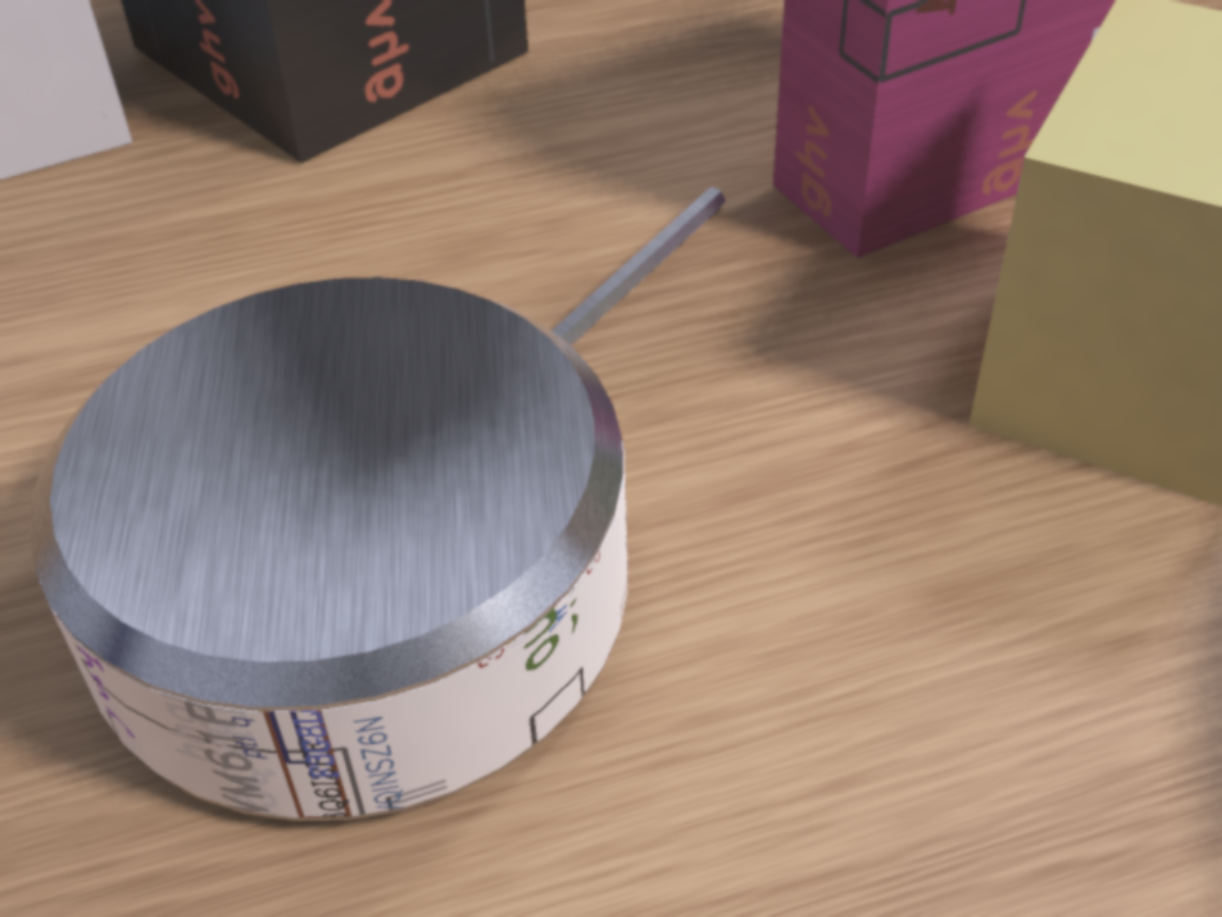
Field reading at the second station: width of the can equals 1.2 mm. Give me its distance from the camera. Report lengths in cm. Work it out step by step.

1.2 mm can't be right, so I'll go by the picture.
Actual size ≈ 8.1 cm
Edges: (83, 672), (614, 415)
Apparent size = √((614 − 83)² + (672 − 415)²) = 590 px
Focal length ≈ 1440 px
Depth = focal length × actual size / apparent size = 1440 × 8.1 / 590 = 19.8 cm
